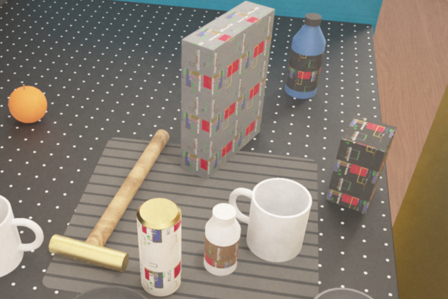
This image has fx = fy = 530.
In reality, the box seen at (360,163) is 66 mm wide.
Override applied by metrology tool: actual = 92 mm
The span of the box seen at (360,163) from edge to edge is 92 mm.
